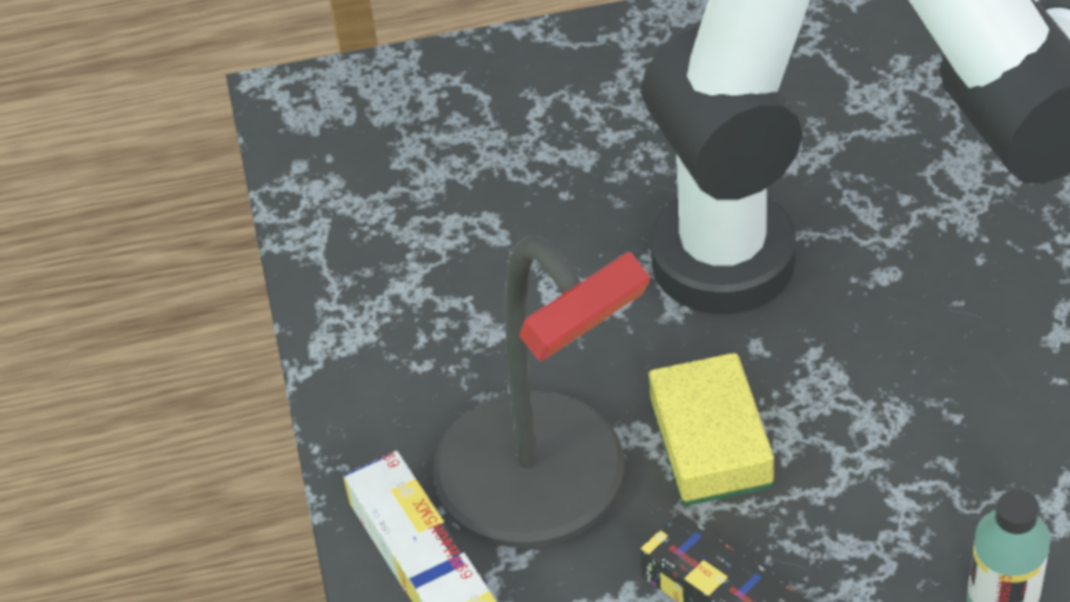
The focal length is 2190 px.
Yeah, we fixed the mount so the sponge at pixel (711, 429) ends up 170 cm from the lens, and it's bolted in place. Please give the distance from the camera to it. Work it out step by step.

Distance from the camera = 170.0 cm (your figure)
No estimate is needed, so the answer is 170.0 cm.
